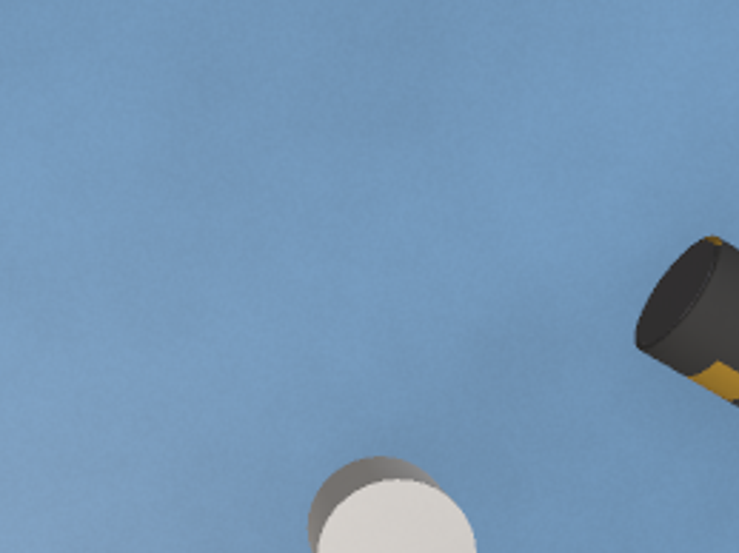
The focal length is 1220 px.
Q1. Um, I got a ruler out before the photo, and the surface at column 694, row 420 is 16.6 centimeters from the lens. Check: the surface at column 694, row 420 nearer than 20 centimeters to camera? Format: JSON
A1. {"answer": true}

